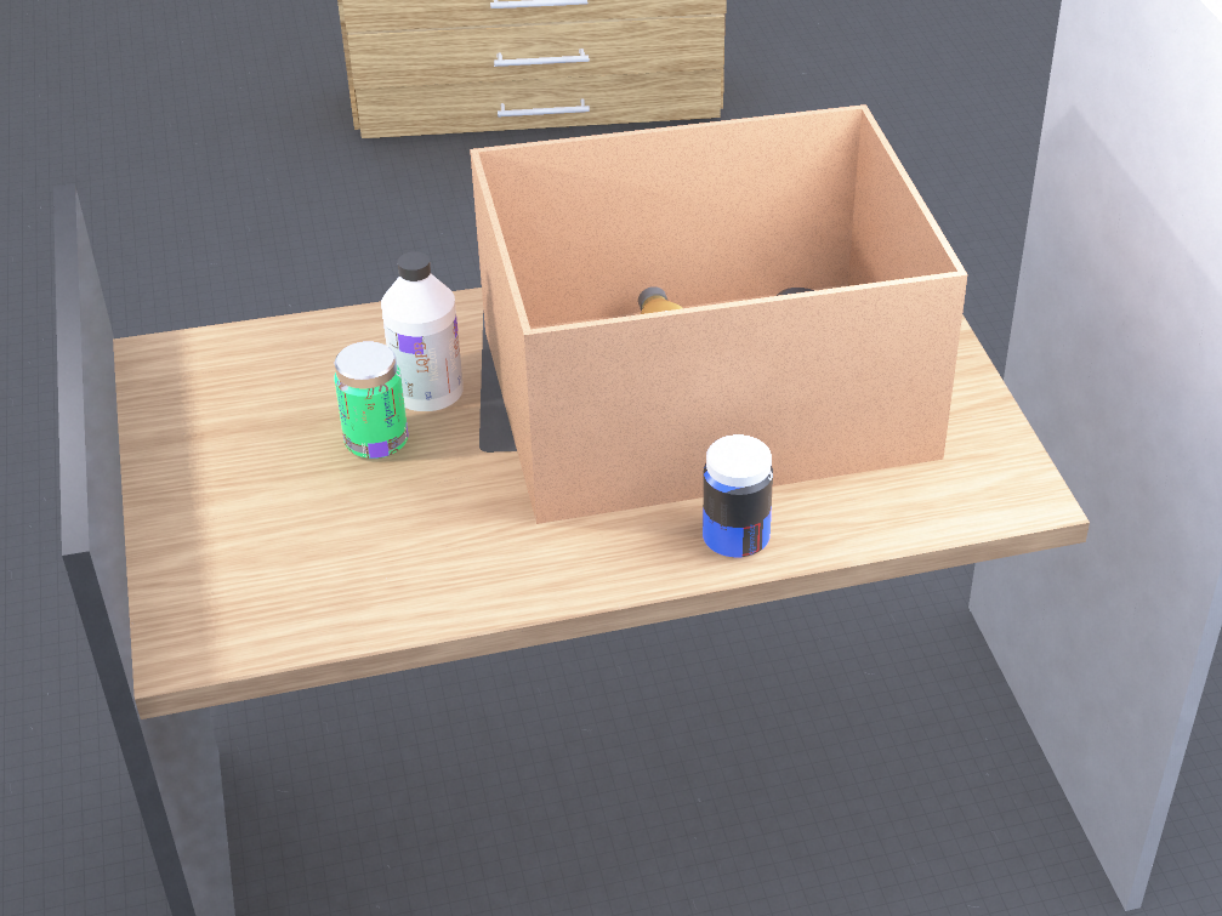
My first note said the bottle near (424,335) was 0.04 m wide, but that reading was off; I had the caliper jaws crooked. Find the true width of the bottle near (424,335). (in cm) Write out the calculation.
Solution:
Distance ~ 178.2 cm
Opposite edges: (386, 336), (456, 327)
Span in pixels = sqrt((456 - 386)**2 + (336 - 327)**2) = 71 px
Focal length ~ 1860 px
Real span = distance * span in pixels / focal length = 178.2 * 71 / 1860 = 6.8 cm
